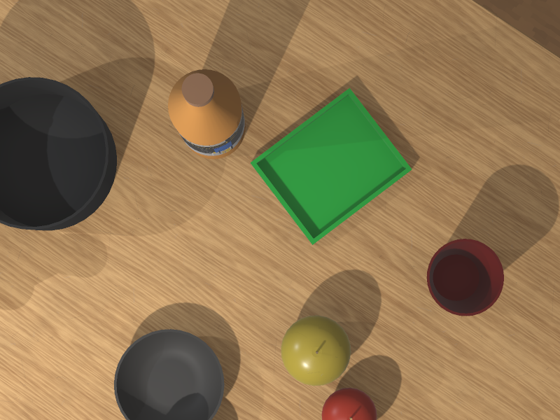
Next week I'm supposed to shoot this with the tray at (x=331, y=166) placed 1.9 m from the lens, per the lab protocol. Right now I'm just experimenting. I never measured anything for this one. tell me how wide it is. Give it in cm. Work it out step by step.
Distance from the camera ≈ 149.4 cm
Edge pixels: (281, 203), (380, 128)
Size in the image = √((380 - 281)² + (203 - 128)²) = 124 px
Focal length ≈ 1270 px
Physical size = distance from the camera · size in the image / focal length = 149.4 · 124 / 1270 = 14.6 cm
